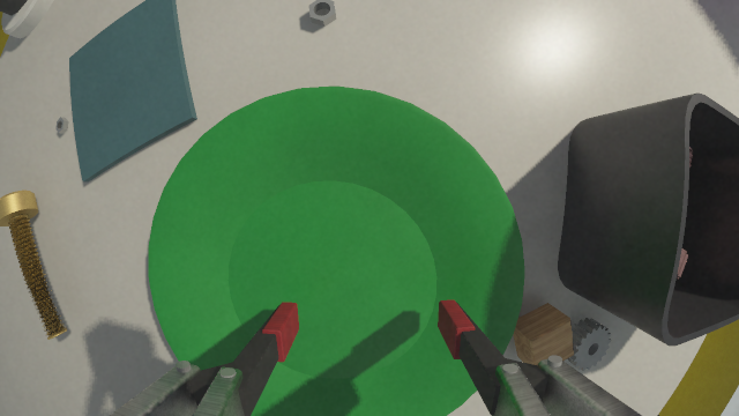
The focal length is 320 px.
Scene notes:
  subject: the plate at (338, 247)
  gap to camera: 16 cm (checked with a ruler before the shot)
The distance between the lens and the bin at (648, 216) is 9.9 cm.
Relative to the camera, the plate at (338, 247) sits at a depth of 16 cm.
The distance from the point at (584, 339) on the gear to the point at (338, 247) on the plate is 16.5 cm.
